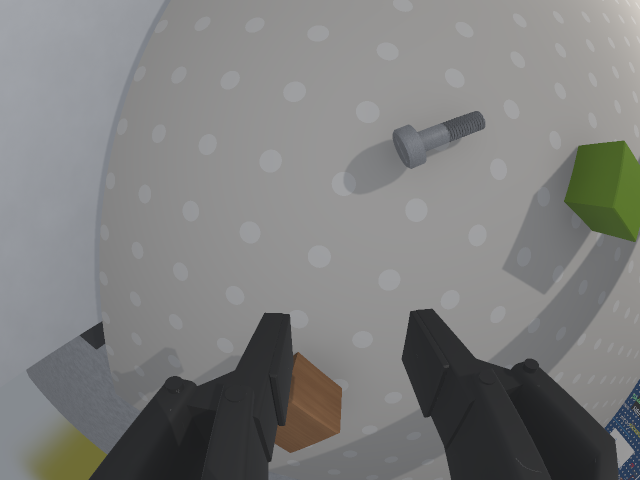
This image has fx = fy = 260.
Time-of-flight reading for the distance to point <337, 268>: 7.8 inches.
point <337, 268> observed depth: 7.8 inches
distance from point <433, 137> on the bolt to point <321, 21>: 5.3 inches
